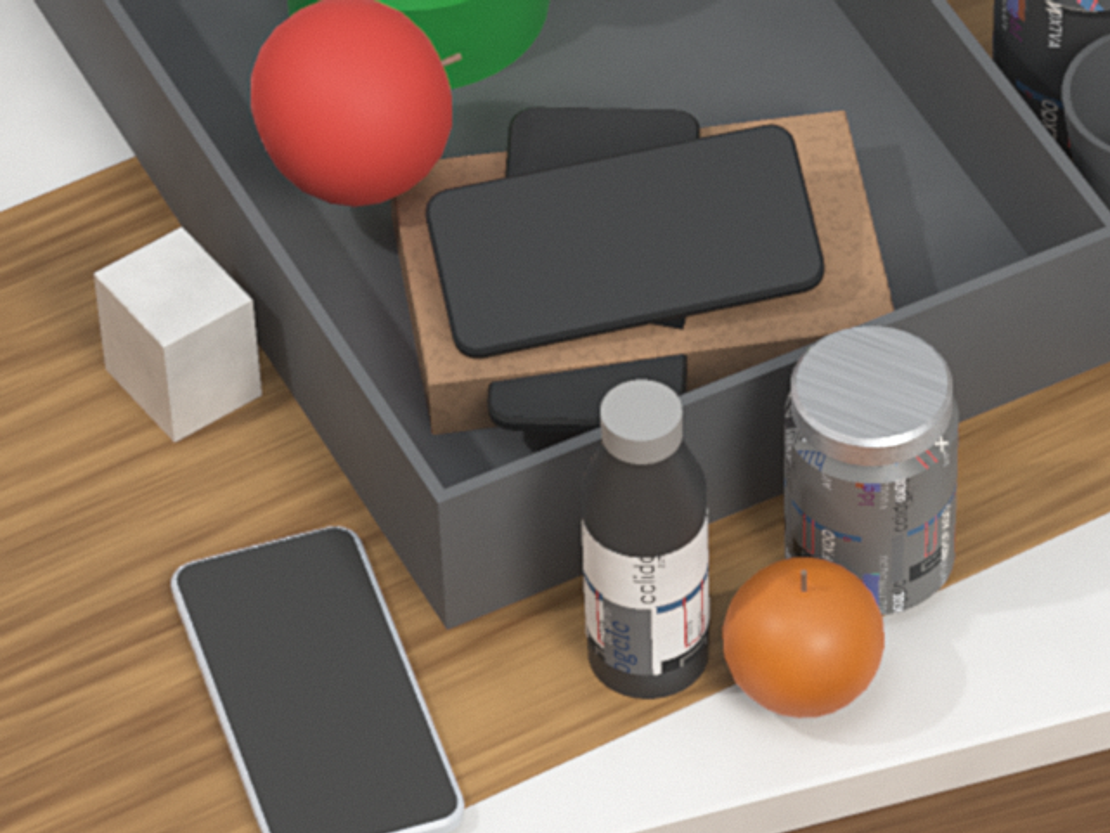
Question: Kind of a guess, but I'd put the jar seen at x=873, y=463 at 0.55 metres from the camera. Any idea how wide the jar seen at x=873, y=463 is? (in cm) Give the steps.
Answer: Depth ≈ 246.1 cm
Opposite edges: (785, 470), (956, 470)
Apparent size = 956 - 785 = 171 px
Focal length ≈ 6460 px
Physical size = depth · apparent size / focal length = 246.1 · 171 / 6460 = 6.5 cm
